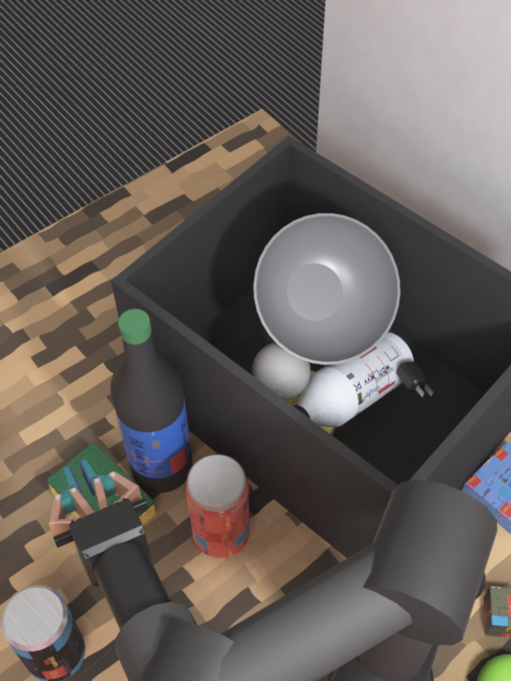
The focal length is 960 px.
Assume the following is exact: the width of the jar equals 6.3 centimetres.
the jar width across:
6.3 centimetres
